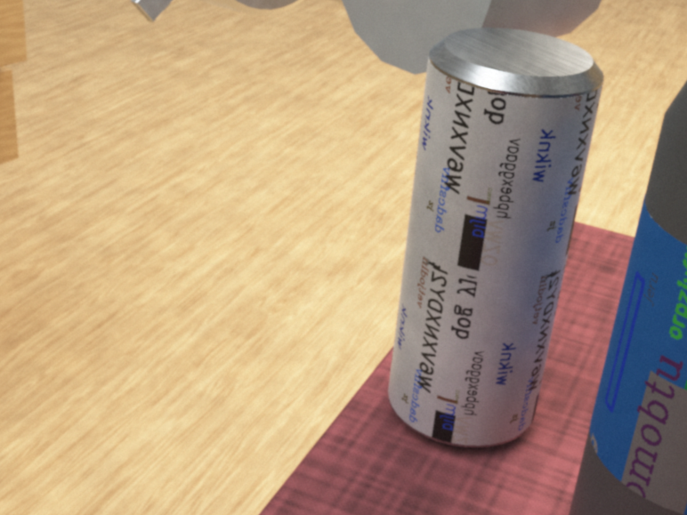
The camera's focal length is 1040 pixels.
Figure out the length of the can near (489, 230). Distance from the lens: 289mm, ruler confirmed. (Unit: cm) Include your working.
Depth ≈ 28.9 cm (as stated)
Opposite edges: (441, 444), (523, 30)
Apparent span = √((523 − 441)² + (444 − 30)²) = 422 px
True span = depth × apparent span ÷ focal length = 28.9 × 422 ÷ 1040 = 11.7 cm
